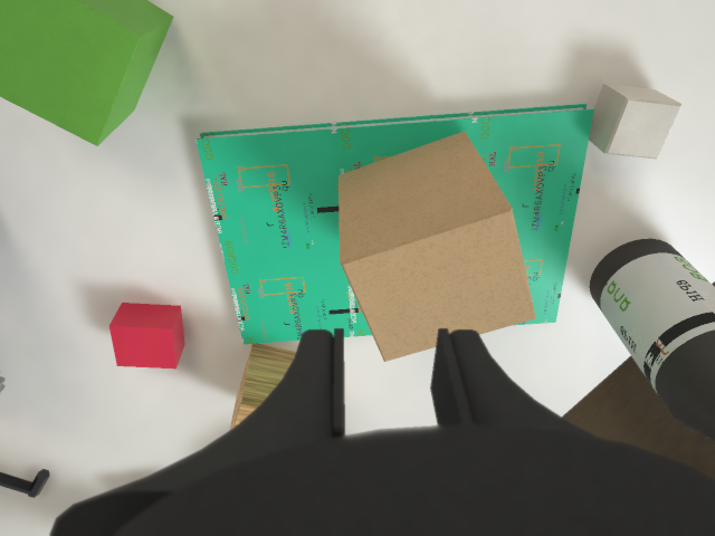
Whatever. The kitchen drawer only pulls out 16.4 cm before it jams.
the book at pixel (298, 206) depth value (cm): 26.2
